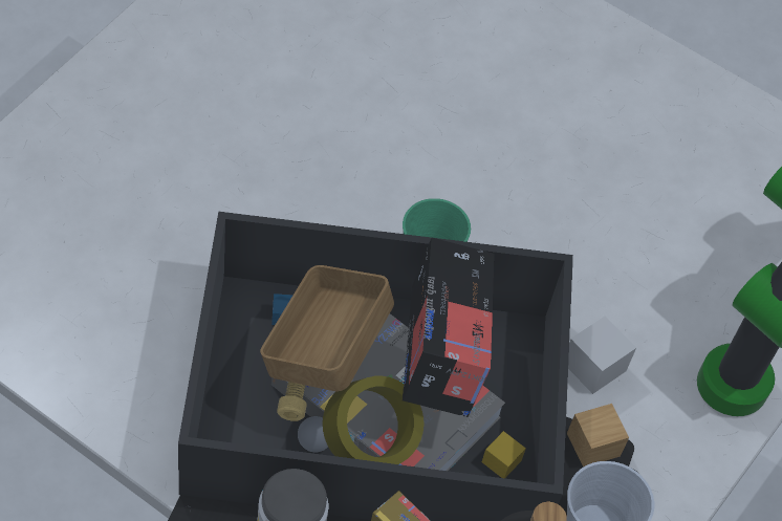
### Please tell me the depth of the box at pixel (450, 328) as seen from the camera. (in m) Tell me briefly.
Approximately 1.76 m.

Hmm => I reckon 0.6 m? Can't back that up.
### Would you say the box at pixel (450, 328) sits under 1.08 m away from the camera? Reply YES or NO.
NO

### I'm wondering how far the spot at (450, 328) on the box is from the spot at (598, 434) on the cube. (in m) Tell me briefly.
About 0.22 m apart.

